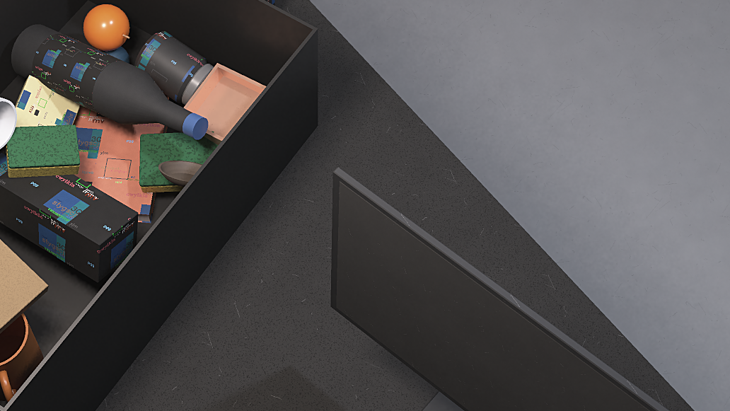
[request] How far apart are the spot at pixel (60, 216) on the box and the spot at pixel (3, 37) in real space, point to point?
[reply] Approximately 0.31 meters.
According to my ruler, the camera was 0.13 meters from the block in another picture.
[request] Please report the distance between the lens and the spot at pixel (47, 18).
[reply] Around 1.87 meters.
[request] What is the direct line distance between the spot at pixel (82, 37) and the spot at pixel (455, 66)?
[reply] They're about 1.26 meters apart.
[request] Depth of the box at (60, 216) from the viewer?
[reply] Depth: 1.63 meters.
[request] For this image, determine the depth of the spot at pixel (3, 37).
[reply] 1.8 meters from the camera.
